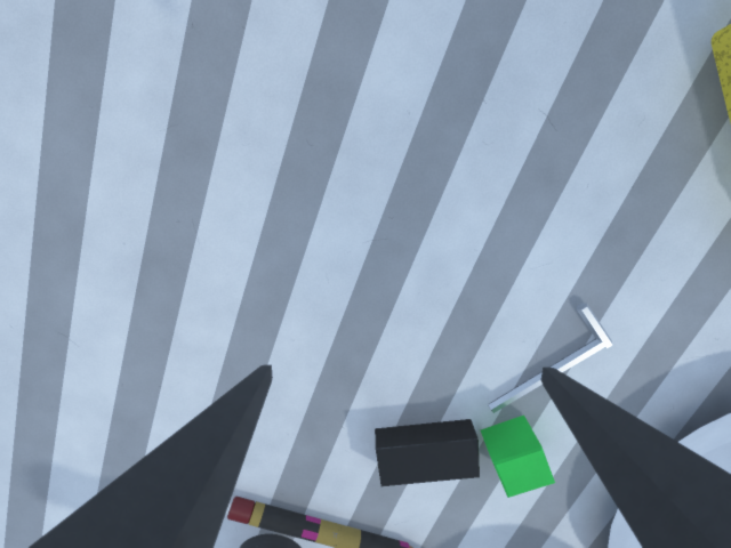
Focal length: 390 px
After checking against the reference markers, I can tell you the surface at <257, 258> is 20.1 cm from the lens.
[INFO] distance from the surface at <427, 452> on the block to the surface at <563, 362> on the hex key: 9.1 cm
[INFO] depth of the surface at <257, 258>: 20.1 cm
